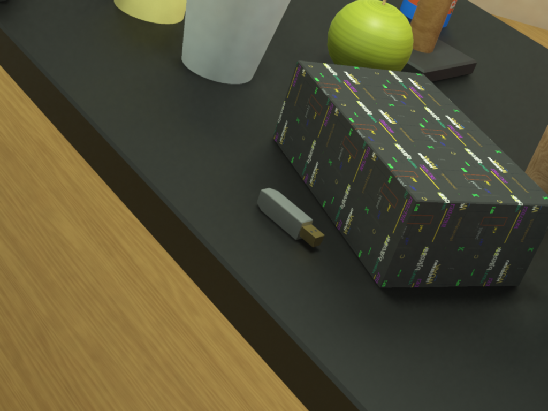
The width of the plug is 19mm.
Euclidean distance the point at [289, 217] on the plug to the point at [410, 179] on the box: 95mm
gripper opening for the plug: 19mm
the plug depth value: 713mm
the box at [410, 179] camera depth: 677mm
